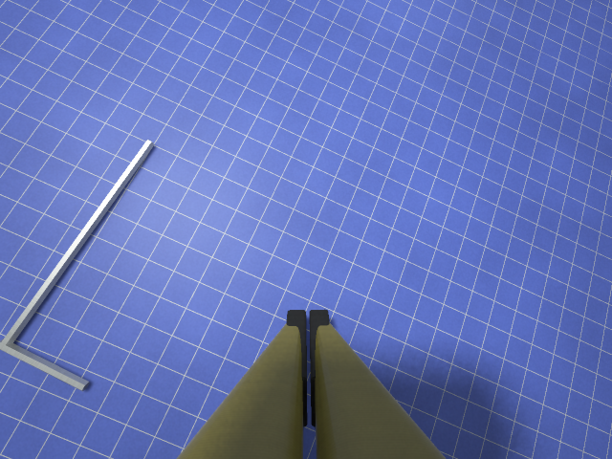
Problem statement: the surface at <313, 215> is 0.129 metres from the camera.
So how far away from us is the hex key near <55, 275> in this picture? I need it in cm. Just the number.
10.9

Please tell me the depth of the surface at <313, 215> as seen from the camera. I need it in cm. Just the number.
12.9

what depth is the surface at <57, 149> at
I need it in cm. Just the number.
12.1

